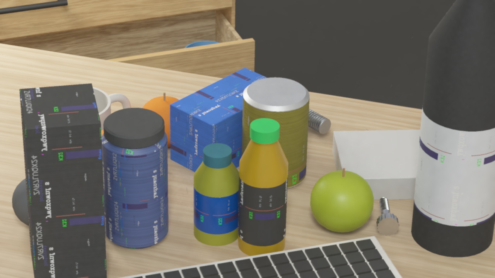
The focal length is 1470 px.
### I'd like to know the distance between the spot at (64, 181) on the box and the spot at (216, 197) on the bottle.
0.18 m

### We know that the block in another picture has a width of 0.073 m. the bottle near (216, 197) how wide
0.05 m

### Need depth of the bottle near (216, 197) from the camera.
1.53 m

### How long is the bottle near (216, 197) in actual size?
0.11 m

